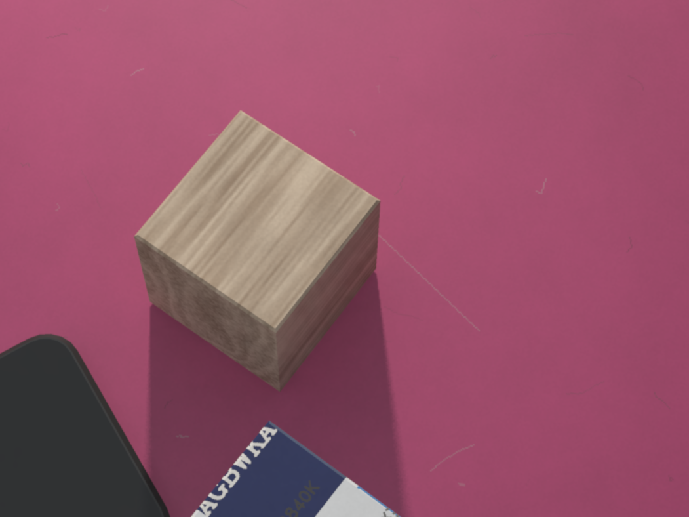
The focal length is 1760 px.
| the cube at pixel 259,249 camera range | 43 centimeters |
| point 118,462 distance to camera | 45 centimeters |
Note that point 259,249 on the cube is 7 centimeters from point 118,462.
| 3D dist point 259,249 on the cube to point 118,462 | 7 centimeters |
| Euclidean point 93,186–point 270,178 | 7 centimeters |
